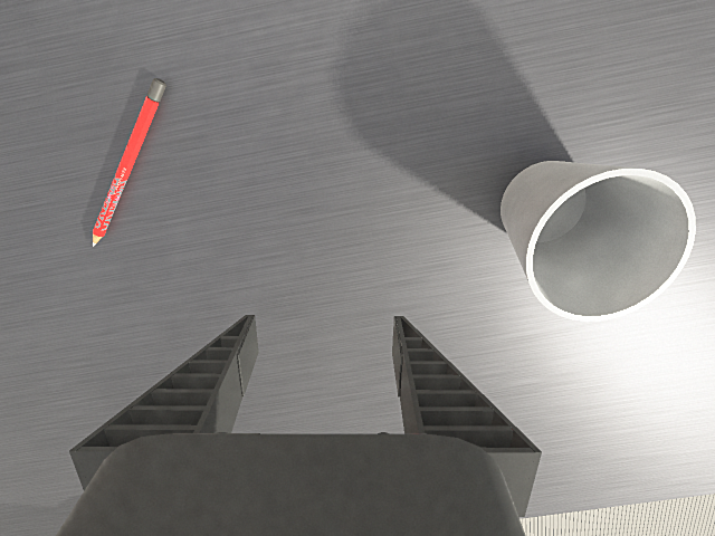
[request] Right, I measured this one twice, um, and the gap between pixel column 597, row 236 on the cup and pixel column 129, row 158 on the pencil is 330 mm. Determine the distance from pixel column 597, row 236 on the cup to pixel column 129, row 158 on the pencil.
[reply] Straight line: 330 mm.
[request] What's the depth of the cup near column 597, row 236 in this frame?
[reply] 301 mm.
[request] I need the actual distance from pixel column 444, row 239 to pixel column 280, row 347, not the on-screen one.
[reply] I get 167 mm.
